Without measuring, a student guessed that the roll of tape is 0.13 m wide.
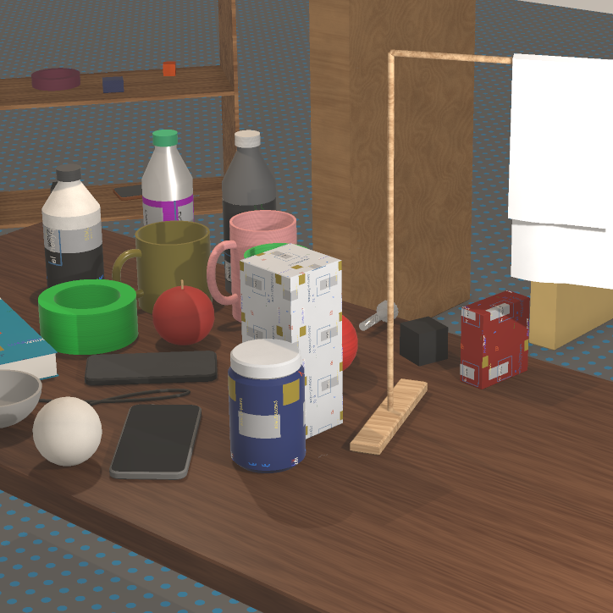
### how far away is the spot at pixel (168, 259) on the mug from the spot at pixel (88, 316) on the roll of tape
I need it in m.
0.14 m

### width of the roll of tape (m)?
0.11 m

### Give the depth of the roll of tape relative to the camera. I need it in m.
1.95 m

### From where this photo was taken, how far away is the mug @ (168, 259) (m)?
2.04 m

